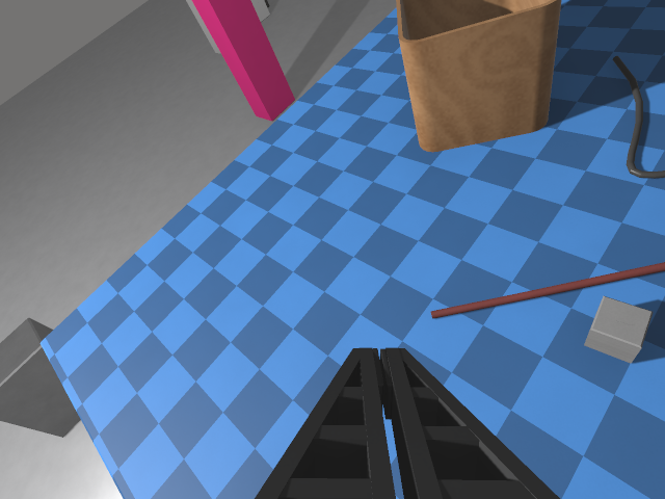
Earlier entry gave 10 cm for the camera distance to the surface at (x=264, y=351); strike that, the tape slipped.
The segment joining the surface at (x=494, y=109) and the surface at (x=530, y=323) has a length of 14 cm.
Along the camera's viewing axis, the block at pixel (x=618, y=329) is 17 cm out.
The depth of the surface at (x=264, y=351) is 24 cm.
